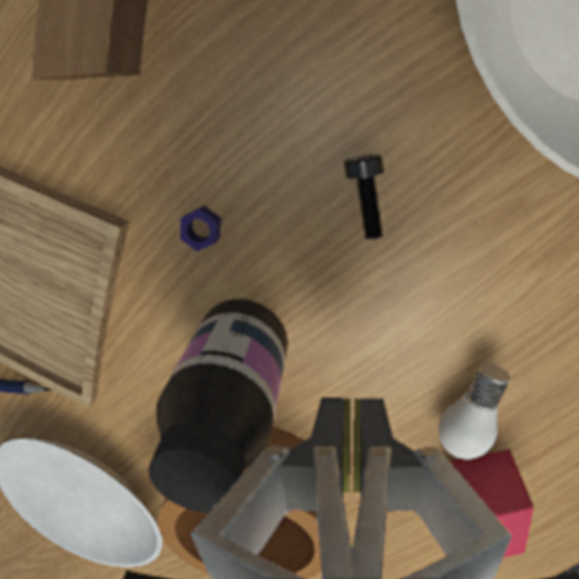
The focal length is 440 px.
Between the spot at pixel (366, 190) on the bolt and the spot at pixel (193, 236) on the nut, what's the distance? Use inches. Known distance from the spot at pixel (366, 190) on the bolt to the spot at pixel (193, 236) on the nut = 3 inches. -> 3
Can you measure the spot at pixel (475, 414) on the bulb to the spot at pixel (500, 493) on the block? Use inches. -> 2.2
